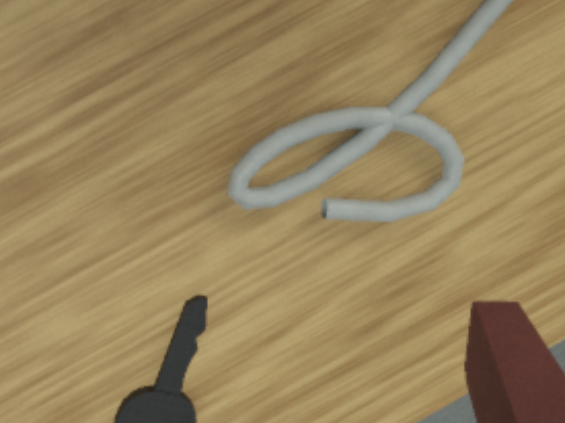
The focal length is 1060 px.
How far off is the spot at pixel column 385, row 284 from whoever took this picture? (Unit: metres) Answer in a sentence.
Seen from the camera, the spot at pixel column 385, row 284 lies at a depth of 0.311m.
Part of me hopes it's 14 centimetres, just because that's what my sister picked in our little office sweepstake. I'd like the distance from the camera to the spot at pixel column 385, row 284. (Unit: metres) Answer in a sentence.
Seen from the camera, the spot at pixel column 385, row 284 lies at a depth of 0.311m.
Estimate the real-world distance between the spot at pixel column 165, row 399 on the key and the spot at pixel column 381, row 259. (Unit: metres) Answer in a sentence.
Taking depth into account, the spot at pixel column 165, row 399 on the key and the spot at pixel column 381, row 259 are 0.074m apart.
